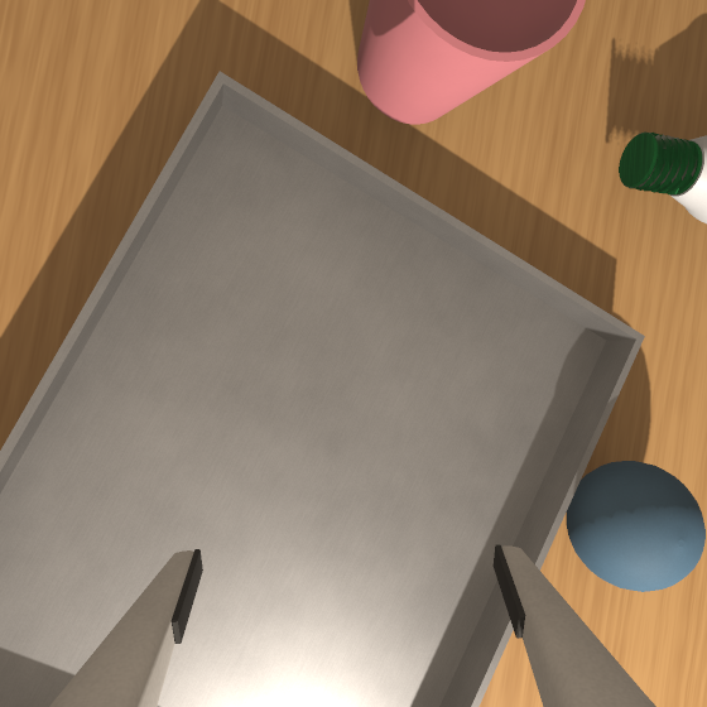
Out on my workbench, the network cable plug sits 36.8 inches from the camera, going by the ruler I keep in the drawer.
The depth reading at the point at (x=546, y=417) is 11.3 inches.
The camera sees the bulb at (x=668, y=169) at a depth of 10.6 inches.
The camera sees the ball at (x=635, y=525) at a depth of 9.6 inches.
